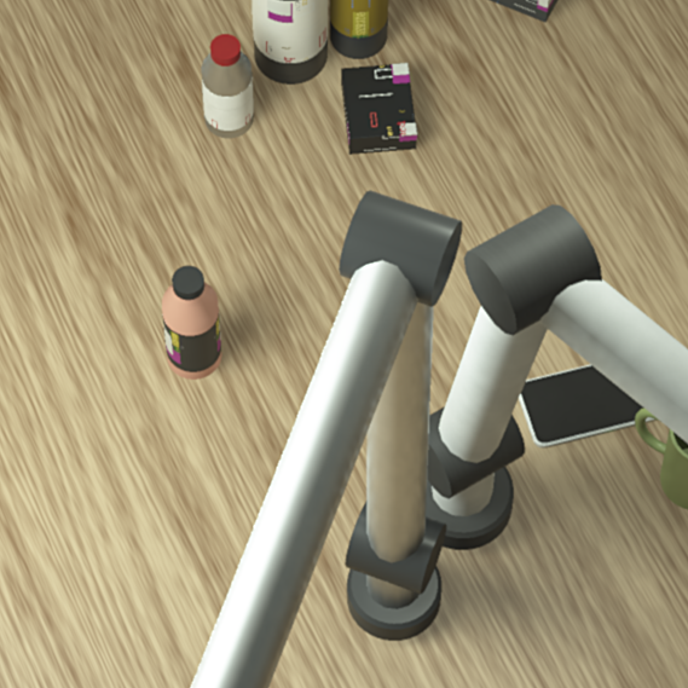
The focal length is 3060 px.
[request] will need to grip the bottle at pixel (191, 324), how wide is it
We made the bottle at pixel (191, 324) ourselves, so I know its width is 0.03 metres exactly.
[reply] 0.03 metres.
